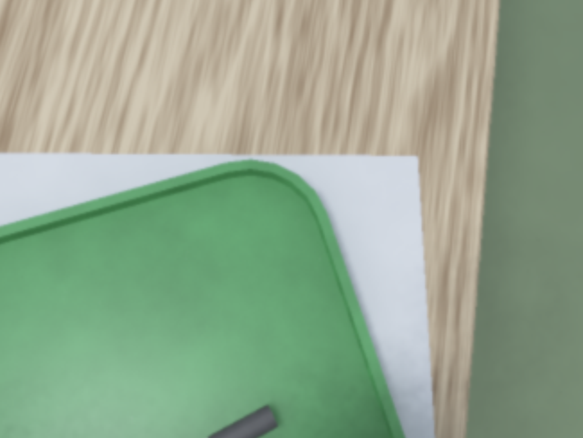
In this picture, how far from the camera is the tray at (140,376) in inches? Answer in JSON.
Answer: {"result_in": 18}
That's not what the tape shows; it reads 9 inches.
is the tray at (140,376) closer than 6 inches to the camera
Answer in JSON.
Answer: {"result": false}
